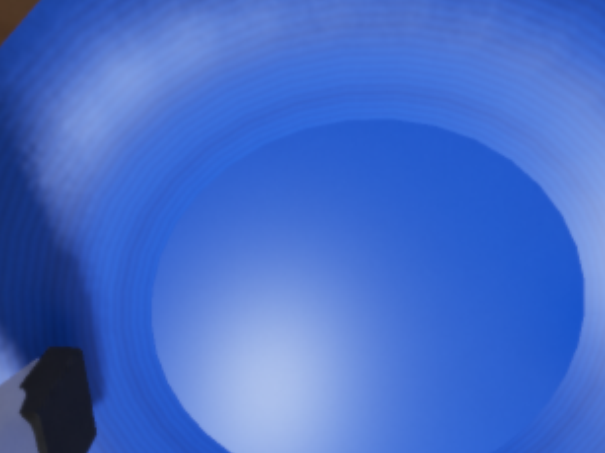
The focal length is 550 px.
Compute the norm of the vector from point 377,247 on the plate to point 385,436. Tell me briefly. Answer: I'd say 1.8in.
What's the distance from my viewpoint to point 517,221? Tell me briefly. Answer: The camera is 3.9in from point 517,221.
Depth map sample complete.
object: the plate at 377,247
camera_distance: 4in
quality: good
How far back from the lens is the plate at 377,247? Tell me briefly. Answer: 4in.
